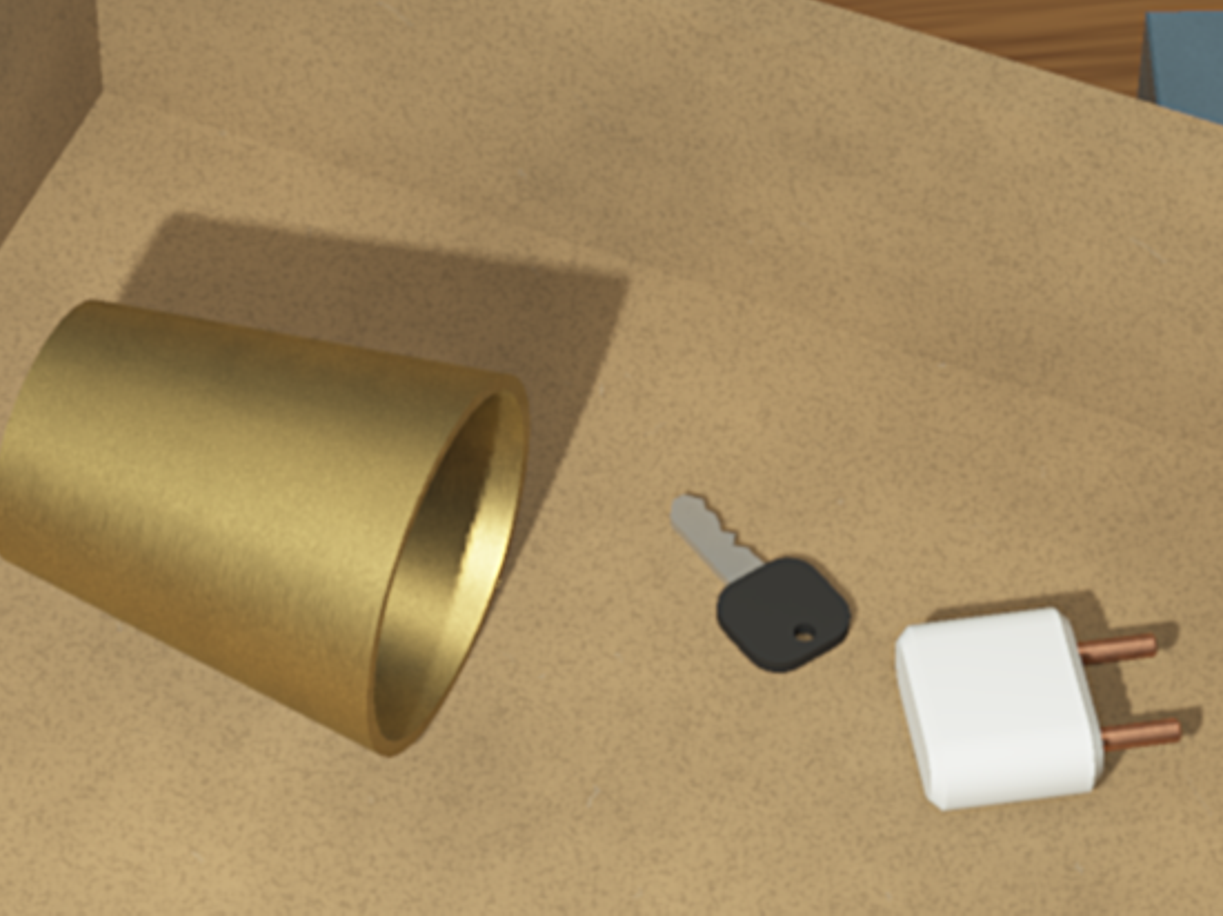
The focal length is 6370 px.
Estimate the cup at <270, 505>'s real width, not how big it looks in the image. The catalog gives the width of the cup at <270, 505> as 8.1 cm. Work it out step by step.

Real size = 8.1 cm, as given
There's nothing to calculate: the width is 8.1 cm.
